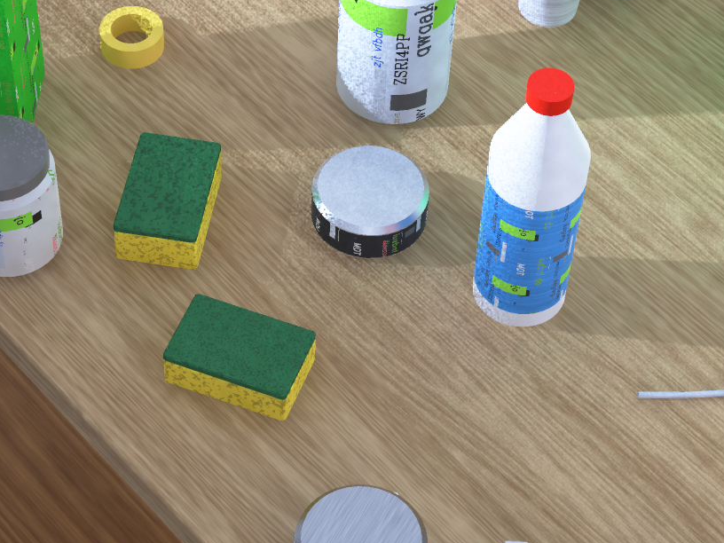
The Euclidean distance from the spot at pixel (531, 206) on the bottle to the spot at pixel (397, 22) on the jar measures 0.2 meters.
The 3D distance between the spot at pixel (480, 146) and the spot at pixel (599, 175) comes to 0.09 meters.
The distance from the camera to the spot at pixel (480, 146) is 1.58 meters.
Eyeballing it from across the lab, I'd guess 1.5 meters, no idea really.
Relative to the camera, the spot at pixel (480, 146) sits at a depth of 1.58 meters.
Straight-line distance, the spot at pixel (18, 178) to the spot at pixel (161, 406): 0.18 meters.
